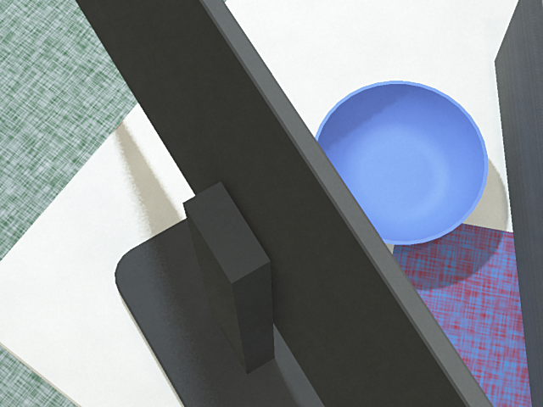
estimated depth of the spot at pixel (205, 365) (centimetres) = 86.5
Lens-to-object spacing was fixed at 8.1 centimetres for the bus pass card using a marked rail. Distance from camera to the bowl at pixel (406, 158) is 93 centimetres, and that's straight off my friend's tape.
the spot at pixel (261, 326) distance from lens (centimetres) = 74.6
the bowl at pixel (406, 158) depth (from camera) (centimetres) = 93
